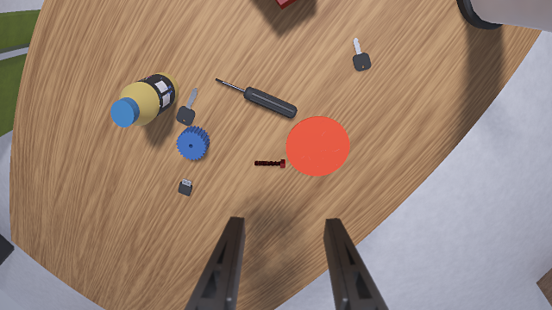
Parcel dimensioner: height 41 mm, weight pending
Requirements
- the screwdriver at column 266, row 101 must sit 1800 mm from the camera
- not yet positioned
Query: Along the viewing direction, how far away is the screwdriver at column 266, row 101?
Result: roughly 351 mm
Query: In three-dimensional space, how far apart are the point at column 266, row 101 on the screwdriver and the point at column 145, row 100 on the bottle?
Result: roughly 147 mm
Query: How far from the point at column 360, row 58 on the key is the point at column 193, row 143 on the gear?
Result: roughly 245 mm
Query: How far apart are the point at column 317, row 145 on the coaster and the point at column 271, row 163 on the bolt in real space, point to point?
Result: roughly 69 mm
